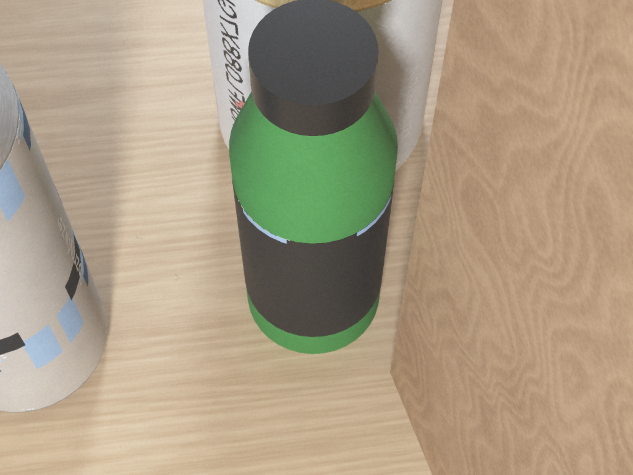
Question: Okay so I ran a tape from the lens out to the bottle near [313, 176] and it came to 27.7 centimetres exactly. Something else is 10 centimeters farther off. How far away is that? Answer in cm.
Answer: 37.7 centimeters

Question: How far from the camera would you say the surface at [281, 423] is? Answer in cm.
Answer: roughly 36 centimeters

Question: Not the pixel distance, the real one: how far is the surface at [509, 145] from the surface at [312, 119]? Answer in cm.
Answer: roughly 7.3 centimeters

